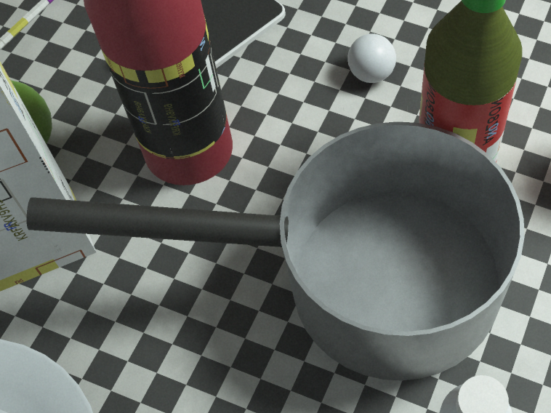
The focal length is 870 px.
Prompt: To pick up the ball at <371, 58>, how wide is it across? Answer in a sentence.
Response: The span of the ball at <371, 58> from edge to edge is 0.041 m.

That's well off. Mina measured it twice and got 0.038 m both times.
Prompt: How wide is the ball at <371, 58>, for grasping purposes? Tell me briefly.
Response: Edge to edge, the ball at <371, 58> spans 0.038 m.

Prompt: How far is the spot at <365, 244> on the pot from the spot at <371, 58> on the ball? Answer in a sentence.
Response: A string stretched from the spot at <365, 244> on the pot to the spot at <371, 58> on the ball would measure 0.153 m.

